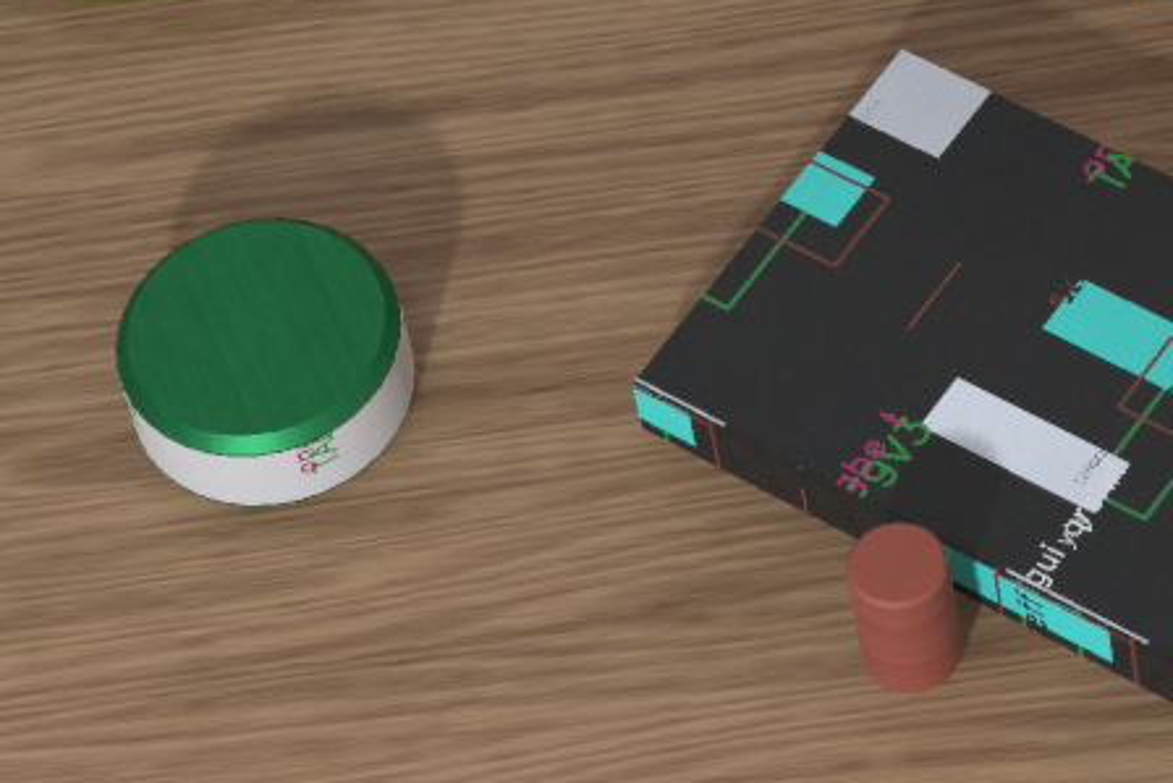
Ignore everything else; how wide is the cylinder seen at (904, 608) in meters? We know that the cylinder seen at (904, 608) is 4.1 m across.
About 0.03 m, going by the photo. Is 4.1 m a typo?
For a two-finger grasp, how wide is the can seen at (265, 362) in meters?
The can seen at (265, 362): about 0.08 m.
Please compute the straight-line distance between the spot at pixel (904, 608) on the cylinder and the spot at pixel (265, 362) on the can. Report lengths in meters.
Around 0.21 m.
